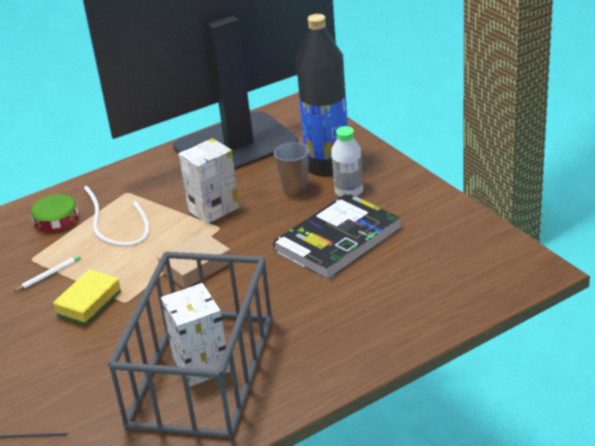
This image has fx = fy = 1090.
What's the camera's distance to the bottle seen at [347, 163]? Roughly 1.98 m from the viewpoint.
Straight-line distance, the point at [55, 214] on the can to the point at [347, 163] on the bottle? The distance is about 0.54 m.
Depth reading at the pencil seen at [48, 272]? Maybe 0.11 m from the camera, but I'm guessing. 1.89 m.
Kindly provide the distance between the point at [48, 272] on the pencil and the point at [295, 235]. 0.43 m
